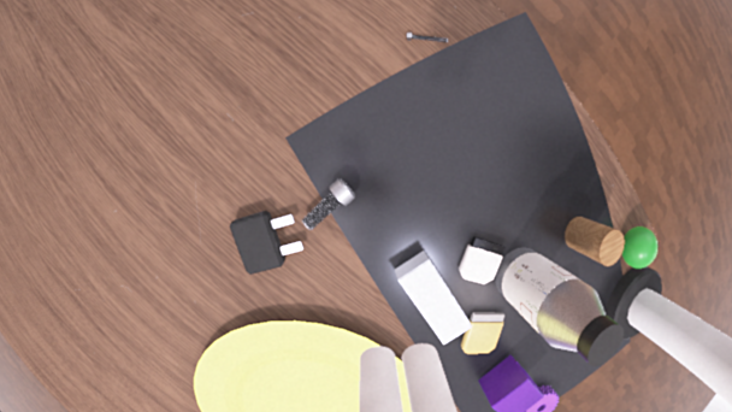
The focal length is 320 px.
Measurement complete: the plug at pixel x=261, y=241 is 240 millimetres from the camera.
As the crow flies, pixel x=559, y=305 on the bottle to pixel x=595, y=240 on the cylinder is 88 millimetres.
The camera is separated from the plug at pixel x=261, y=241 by 240 millimetres.
